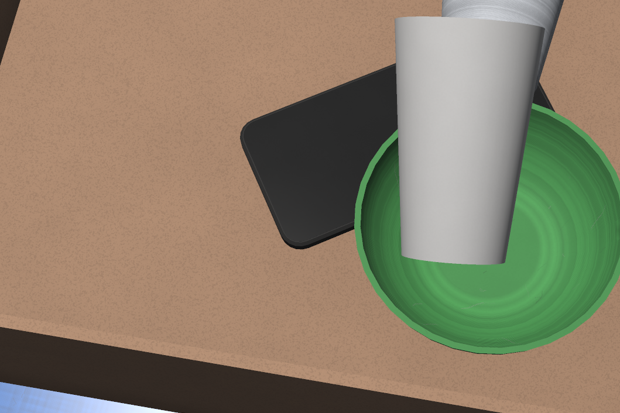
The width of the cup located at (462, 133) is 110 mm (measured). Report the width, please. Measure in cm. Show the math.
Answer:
Actual size ≈ 11.0 cm (from the question)
No estimate is needed, so the answer is 11.0 cm.
